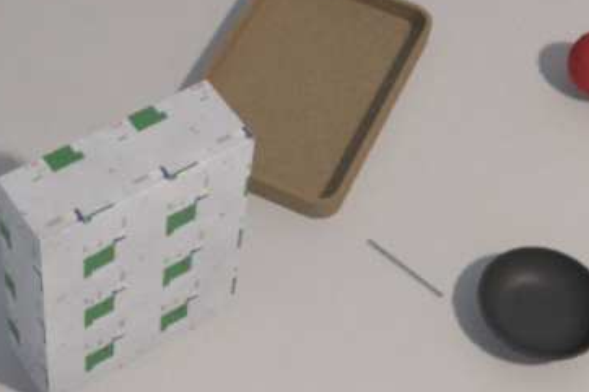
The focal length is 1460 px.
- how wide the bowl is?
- ~9.6 centimeters.
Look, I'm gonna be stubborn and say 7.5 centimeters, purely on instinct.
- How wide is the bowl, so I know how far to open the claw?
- ~9.6 centimeters.
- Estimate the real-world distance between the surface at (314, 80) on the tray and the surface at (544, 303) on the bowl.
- ~27.7 centimeters.
